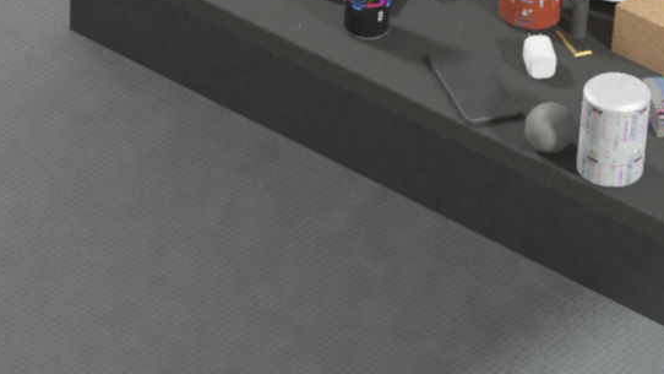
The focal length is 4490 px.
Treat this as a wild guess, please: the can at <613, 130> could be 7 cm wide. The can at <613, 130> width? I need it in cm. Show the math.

Depth ≈ 498.7 cm
Edges: (581, 127), (646, 133)
Size in pixels = √((646 − 581)² + (133 − 127)²) = 65 px
True size = depth × size in pixels / focal length = 498.7 × 65 / 4490 = 7.2 cm
